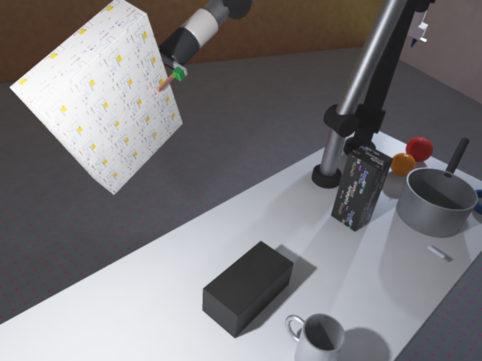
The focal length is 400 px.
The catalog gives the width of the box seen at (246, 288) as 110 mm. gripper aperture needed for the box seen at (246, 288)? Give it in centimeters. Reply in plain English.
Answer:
The width across the box seen at (246, 288) works out to 11 cm.
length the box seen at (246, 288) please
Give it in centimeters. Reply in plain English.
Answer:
The true length of the box seen at (246, 288), not its pixel size, is 18.8 cm.
